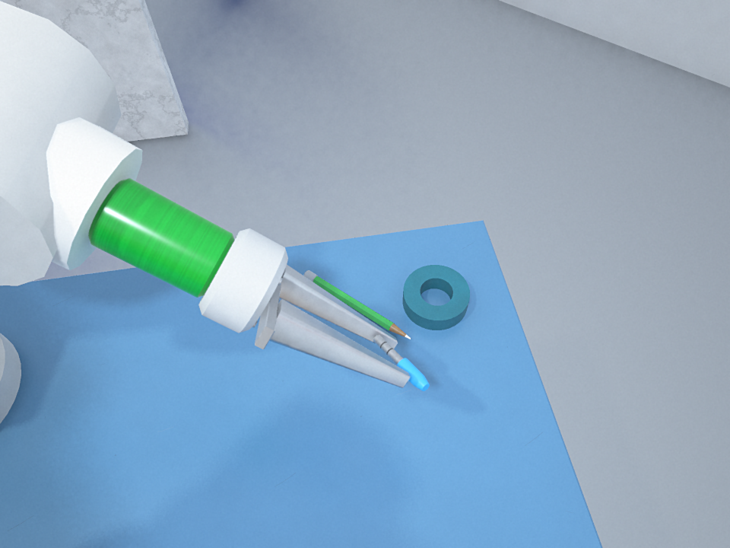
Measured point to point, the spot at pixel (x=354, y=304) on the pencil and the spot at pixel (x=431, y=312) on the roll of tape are 3 inches apart.
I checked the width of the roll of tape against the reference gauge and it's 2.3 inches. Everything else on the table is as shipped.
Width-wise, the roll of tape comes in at 2.3 inches.
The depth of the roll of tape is 18.8 inches.
